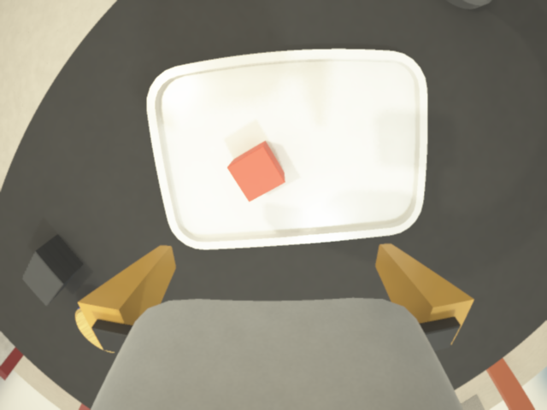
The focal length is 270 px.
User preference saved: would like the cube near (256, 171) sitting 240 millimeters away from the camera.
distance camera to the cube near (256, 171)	200 millimeters
